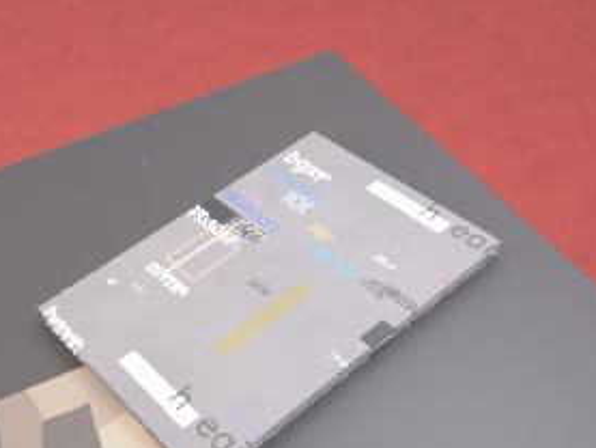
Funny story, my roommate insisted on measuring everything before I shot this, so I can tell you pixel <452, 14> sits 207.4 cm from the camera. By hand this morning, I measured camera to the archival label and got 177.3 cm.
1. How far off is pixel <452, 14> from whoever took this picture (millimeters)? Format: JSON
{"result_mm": 2074}
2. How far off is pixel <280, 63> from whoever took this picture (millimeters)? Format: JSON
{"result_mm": 1960}
